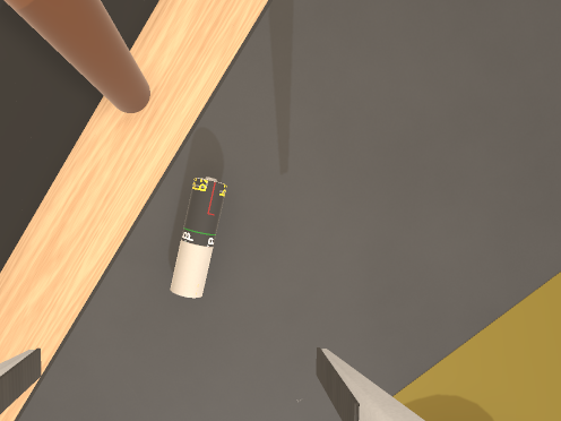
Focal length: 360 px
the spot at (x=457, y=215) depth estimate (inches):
7
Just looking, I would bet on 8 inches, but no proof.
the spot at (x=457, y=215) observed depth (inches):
7
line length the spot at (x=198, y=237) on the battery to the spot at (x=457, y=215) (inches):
5
